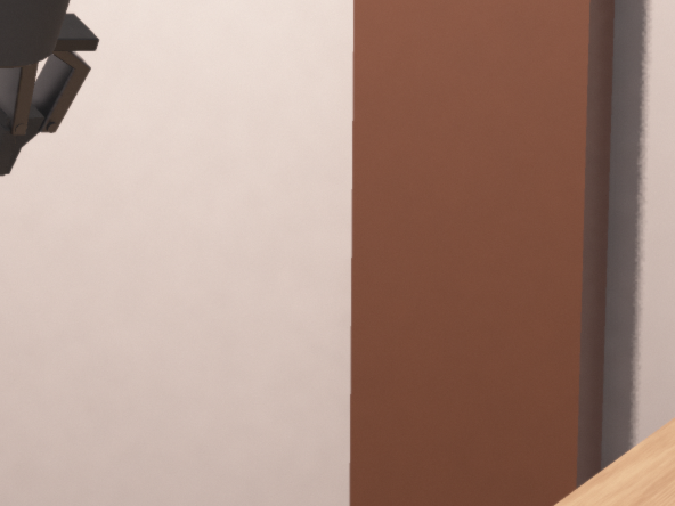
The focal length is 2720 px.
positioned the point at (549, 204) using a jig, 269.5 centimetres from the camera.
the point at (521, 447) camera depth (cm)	275.8
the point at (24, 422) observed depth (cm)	306.5
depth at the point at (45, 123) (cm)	89
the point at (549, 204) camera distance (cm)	269.5
